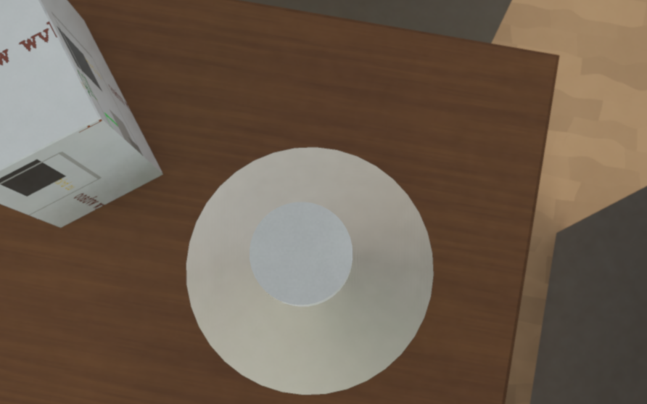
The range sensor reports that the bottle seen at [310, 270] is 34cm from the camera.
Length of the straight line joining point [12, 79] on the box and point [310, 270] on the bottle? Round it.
21cm
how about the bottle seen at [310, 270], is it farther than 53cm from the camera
No
